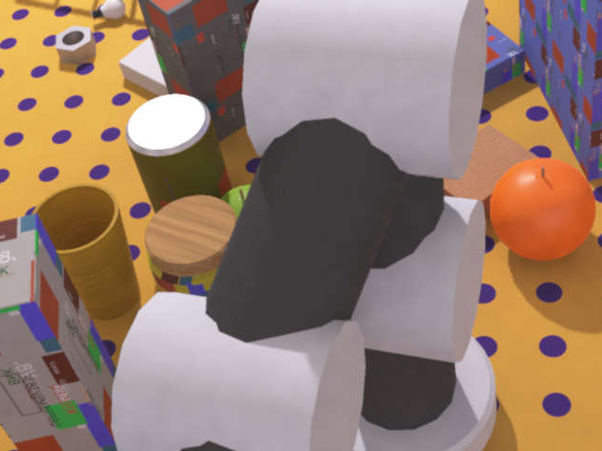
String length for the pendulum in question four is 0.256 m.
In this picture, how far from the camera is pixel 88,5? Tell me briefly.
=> Depth: 1.226 m.
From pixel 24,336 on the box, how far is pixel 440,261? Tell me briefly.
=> I get 0.269 m.
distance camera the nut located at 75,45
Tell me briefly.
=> The camera is 1.145 m from the nut located at 75,45.
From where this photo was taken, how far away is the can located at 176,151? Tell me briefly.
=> Maybe 0.883 m.
